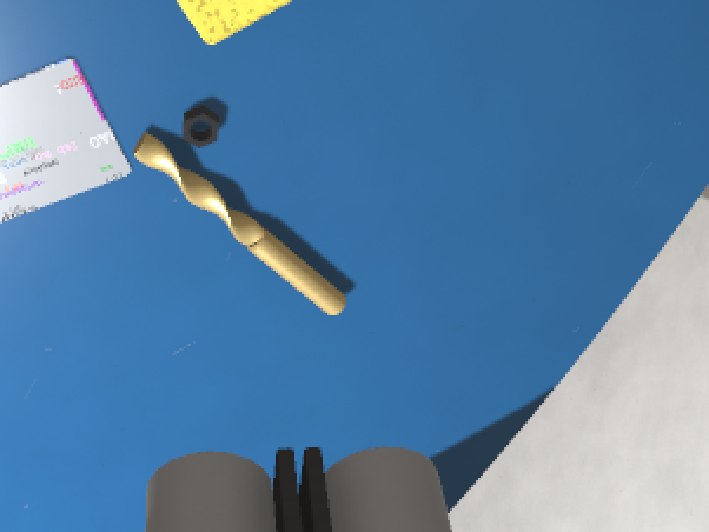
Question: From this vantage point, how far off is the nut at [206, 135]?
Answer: approx. 359 millimetres

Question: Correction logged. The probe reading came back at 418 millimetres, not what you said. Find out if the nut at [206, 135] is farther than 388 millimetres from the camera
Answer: yep

